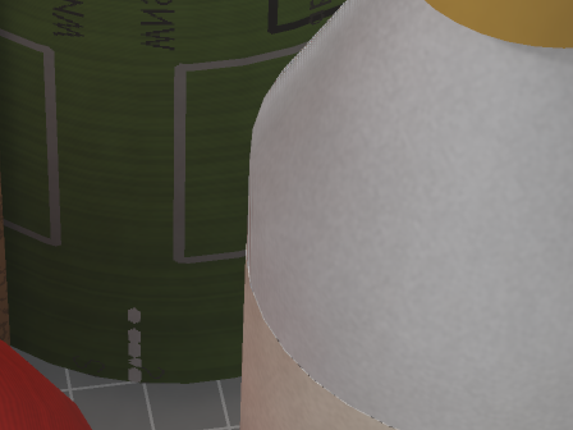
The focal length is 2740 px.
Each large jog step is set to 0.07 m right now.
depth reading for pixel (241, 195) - 0.356 m
